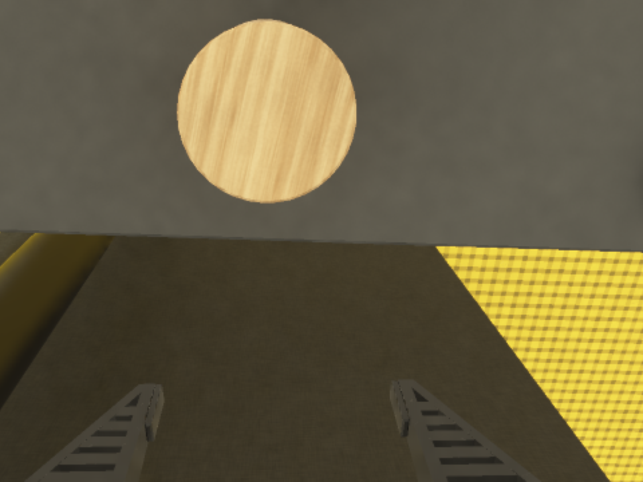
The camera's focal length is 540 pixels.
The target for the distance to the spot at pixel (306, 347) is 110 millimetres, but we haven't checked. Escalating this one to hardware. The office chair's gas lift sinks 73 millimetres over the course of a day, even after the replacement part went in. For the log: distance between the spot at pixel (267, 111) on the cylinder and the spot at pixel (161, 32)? 79 millimetres
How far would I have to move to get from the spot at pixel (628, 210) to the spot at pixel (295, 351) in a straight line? 591 millimetres
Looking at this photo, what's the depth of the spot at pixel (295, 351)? 782 millimetres
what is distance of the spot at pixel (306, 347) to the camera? 794 millimetres
